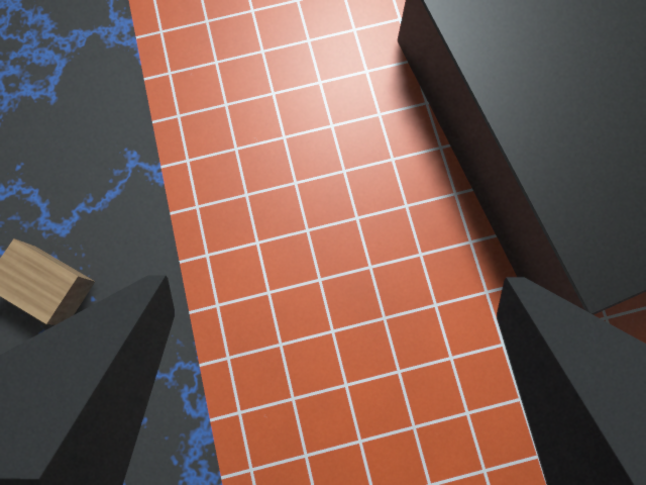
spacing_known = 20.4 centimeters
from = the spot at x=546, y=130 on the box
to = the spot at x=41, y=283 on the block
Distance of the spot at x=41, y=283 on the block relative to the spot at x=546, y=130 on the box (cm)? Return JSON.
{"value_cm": 20.4}
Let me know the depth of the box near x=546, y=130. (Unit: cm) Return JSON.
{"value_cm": 18.9}
